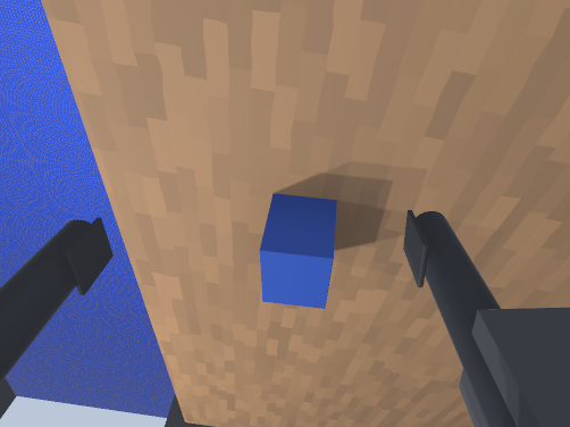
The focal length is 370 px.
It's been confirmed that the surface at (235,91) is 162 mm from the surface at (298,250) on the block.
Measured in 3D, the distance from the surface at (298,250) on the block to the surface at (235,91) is 162 mm.
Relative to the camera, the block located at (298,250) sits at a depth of 372 mm.
